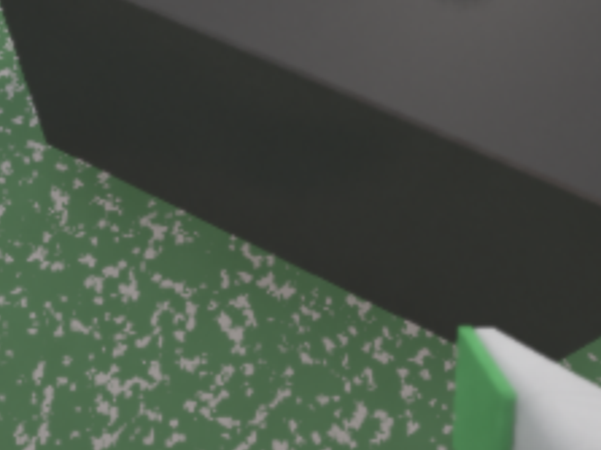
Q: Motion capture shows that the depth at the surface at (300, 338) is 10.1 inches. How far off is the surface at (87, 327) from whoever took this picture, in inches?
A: 9.7 inches
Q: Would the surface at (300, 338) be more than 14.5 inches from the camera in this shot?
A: No
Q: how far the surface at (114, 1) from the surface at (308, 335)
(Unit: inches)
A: 5.5 inches
